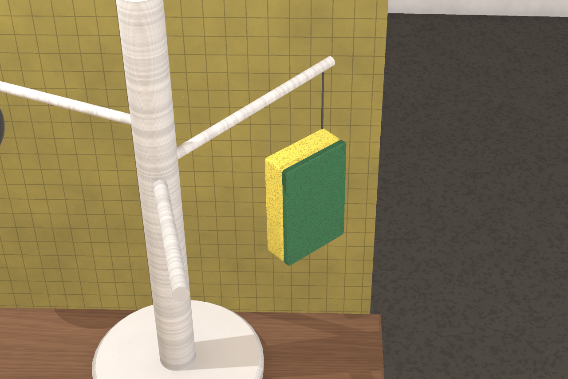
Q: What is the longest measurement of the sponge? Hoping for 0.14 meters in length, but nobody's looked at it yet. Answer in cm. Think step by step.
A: Depth ≈ 75.8 cm
Endpoints: (305, 137), (305, 256)
Apparent span = 256 - 137 = 119 px
Focal length ≈ 1040 px
Actual span = depth · apparent span / focal length = 75.8 · 119 / 1040 = 8.7 cm
